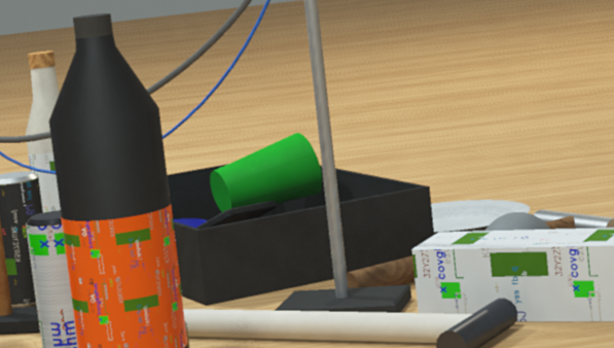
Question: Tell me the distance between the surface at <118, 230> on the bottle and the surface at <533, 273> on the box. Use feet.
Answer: Close to 1.3 ft.

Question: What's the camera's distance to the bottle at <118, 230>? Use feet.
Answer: The camera is 4.8 ft from the bottle at <118, 230>.

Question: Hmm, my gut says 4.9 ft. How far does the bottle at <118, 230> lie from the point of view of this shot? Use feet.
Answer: The depth is 4.8 ft.

